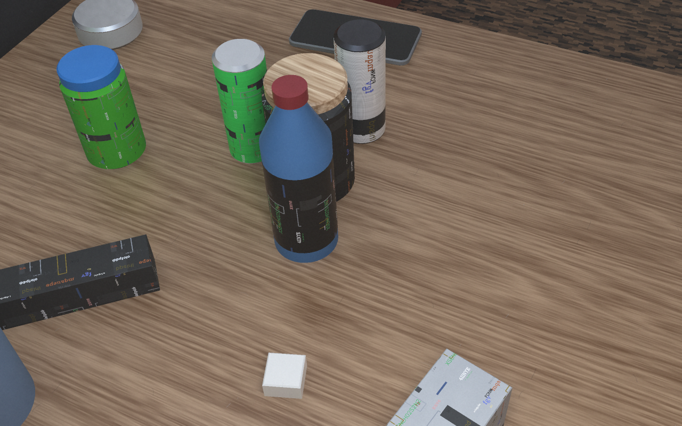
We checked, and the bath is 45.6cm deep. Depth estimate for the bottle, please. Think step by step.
True size ~ 6.3 cm
Opposite edges: (263, 171), (334, 166)
Size in the image = sqrt((334 - 263)**2 + (171 - 166)**2) = 71 px
Focal length ~ 810 px
Depth = focal length * true size / size in the image = 810 * 6.3 / 71 = 71.9 cm
